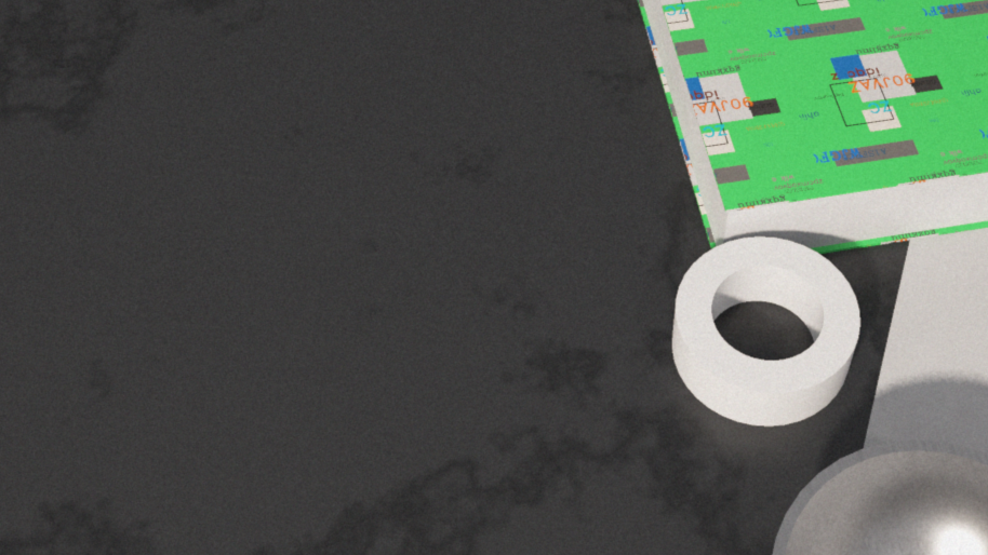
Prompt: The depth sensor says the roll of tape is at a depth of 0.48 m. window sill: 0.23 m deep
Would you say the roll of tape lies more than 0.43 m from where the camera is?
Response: Yes

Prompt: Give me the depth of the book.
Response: About 0.53 m

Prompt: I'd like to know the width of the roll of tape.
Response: About 0.06 m

